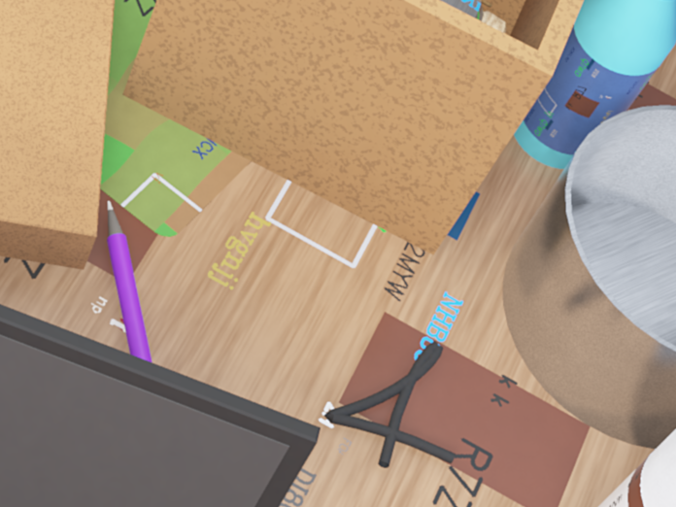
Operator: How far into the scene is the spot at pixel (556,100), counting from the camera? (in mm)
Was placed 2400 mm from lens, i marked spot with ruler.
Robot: It's 2400 mm.
